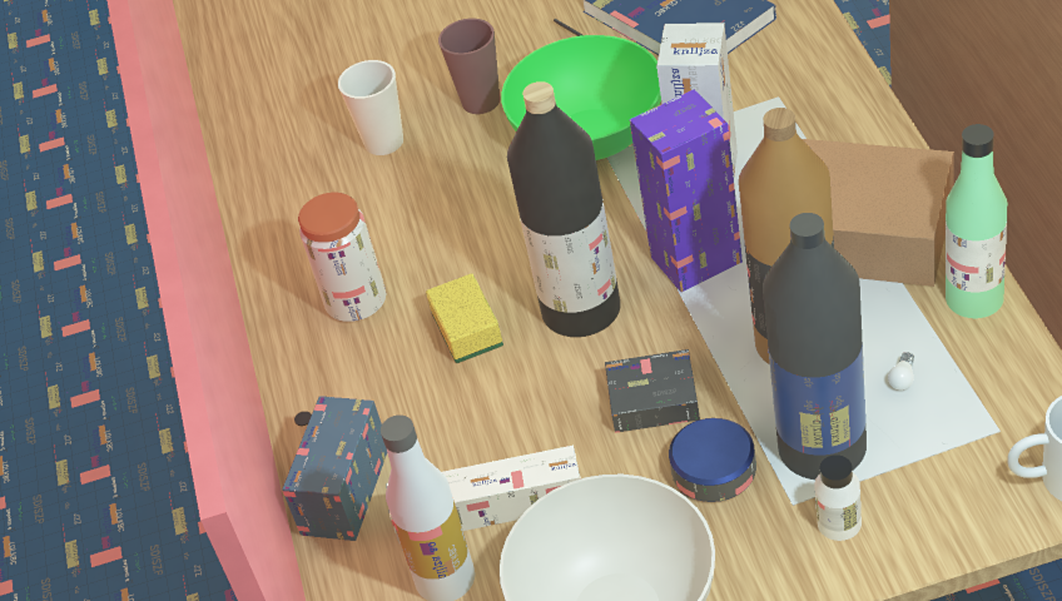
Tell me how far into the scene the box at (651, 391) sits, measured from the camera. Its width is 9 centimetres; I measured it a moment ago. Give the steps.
True size = 9.0 cm (from the question)
Edges: (610, 397), (694, 384)
Size in the image = sqrt((694 - 610)**2 + (397 - 384)**2) = 85 px
Focal length ~ 1900 px
Depth = focal length * true size / size in the image = 1900 * 9.0 / 85 = 201.2 cm
